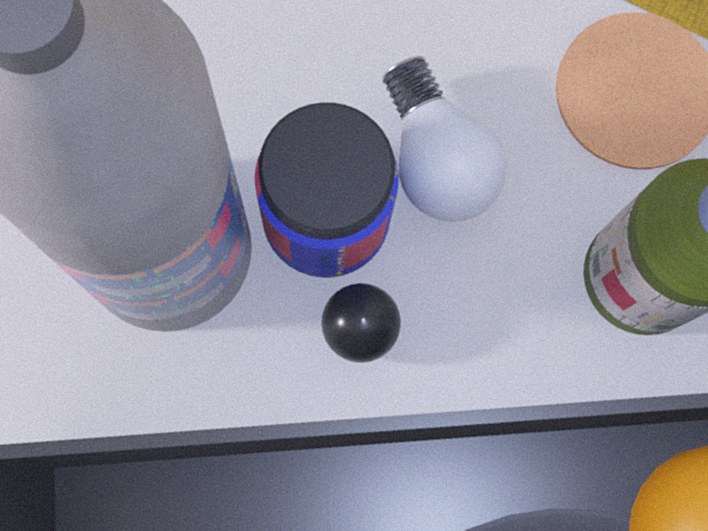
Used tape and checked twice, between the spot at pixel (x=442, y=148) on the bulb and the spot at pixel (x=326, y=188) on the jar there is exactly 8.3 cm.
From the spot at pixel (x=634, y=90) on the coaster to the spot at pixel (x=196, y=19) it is 25.3 cm.
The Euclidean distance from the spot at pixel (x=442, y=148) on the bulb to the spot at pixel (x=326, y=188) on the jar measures 8.3 cm.
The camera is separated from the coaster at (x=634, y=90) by 67.5 cm.
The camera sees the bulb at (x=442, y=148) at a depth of 61 cm.
